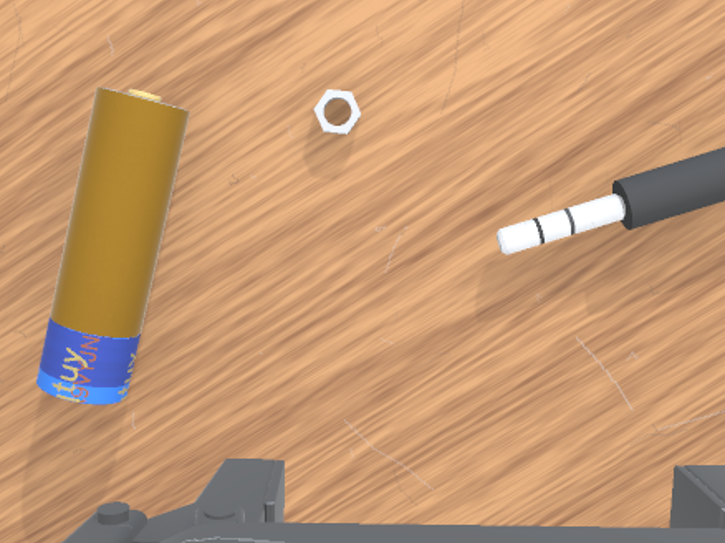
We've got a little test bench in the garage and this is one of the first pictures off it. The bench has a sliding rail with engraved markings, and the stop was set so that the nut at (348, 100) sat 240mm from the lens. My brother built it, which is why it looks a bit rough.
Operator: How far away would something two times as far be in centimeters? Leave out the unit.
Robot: 48
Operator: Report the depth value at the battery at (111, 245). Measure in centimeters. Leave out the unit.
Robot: 22.6
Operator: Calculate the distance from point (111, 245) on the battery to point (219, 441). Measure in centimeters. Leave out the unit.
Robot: 7.3
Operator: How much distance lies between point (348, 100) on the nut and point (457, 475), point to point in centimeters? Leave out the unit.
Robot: 12.1
